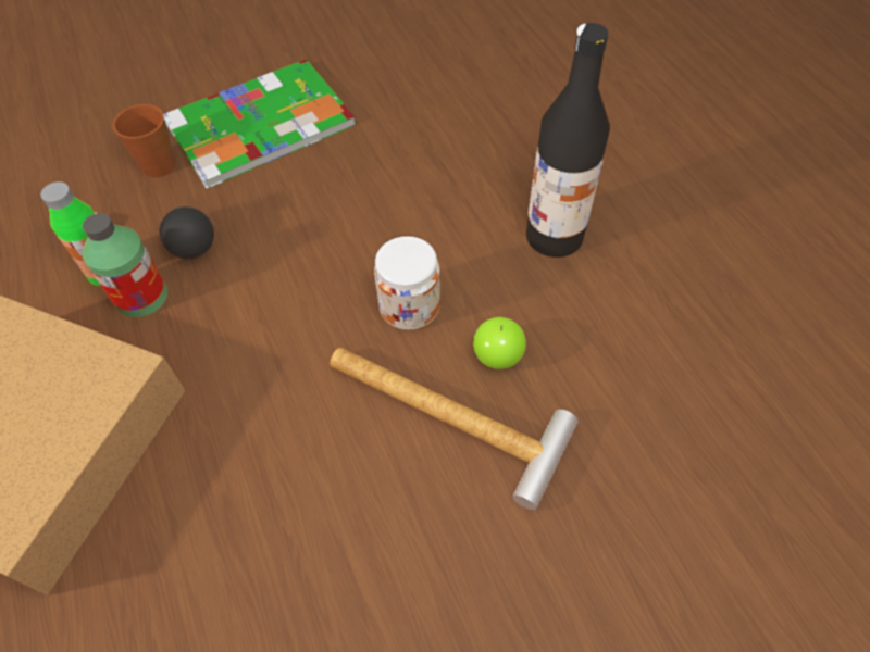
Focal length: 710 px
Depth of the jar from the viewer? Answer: 78.8 cm
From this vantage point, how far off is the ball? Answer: 88.1 cm
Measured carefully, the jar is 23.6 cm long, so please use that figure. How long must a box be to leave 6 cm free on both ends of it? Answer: 35.6 cm
